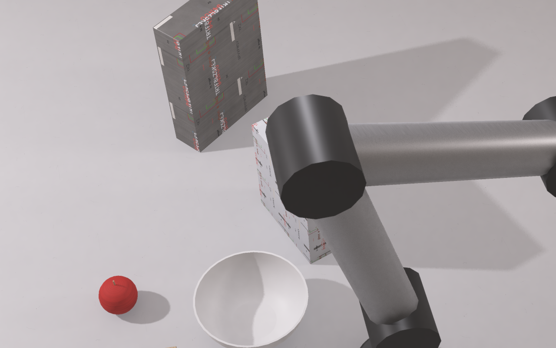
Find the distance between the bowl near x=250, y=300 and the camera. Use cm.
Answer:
149.2 centimeters
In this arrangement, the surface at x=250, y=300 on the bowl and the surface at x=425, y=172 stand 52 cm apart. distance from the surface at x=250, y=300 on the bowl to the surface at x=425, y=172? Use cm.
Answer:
52 centimeters
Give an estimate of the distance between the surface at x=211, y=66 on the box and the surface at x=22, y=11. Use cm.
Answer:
61.3 centimeters
